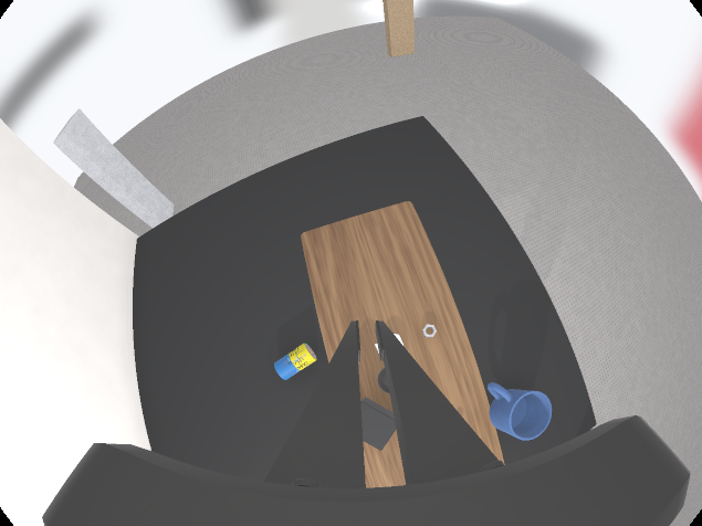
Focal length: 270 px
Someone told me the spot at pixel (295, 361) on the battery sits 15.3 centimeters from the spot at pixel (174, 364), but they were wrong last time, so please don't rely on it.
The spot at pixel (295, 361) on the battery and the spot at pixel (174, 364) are 28.8 centimeters apart.
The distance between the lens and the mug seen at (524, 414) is 31 centimeters.
